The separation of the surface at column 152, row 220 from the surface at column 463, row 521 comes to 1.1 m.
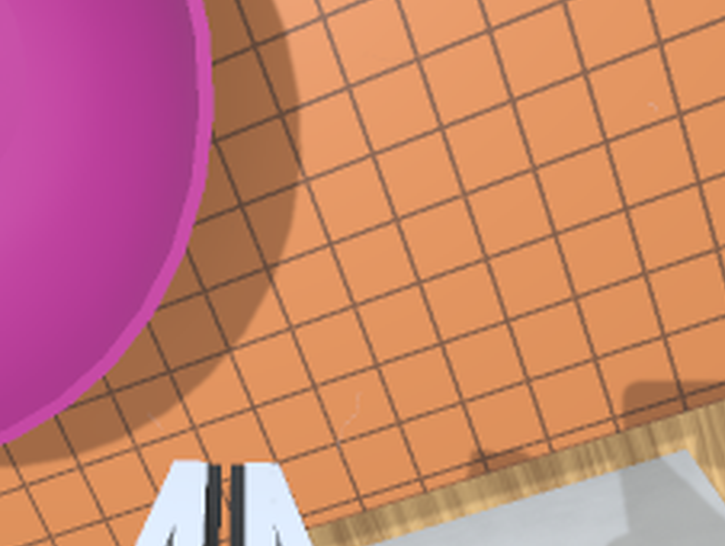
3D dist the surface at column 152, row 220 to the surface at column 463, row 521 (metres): 1.1
